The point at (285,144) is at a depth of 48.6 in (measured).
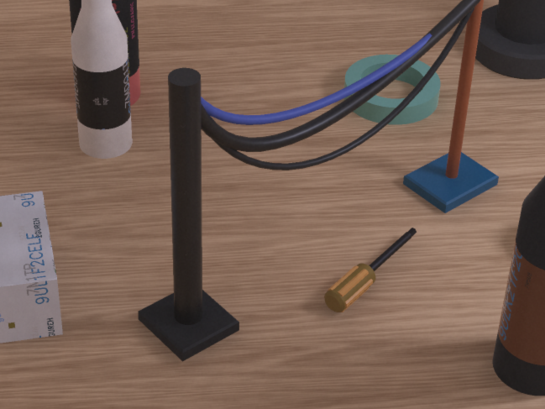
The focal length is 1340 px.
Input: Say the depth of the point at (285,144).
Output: 48.6 in.
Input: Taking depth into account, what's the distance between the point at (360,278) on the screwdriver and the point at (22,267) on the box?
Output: Approximately 12.9 in.
